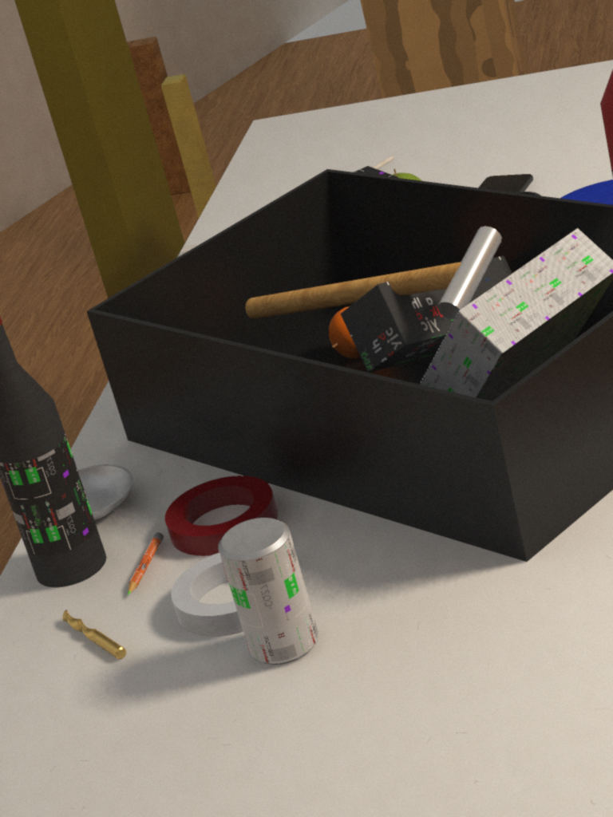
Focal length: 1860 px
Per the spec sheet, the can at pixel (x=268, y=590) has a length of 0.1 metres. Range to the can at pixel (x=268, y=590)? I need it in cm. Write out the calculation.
True size ≈ 10.0 cm (your figure)
Edge pixels: (248, 520), (290, 661)
Size in the image = √((290 - 248)² + (661 - 520)²) = 147 px
Depth = focal length × true size / size in the image = 1860 × 10.0 / 147 = 126.5 cm
